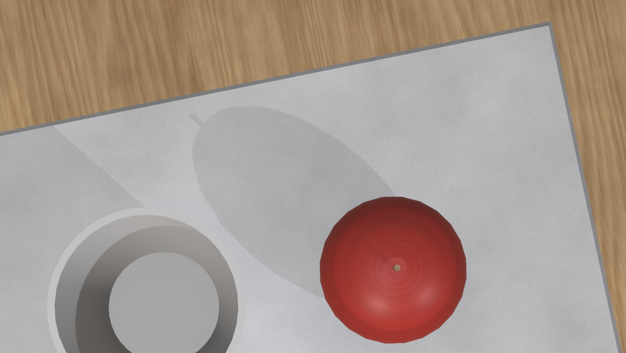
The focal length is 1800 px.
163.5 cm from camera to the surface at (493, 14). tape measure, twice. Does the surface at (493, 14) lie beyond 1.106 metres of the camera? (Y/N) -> Y
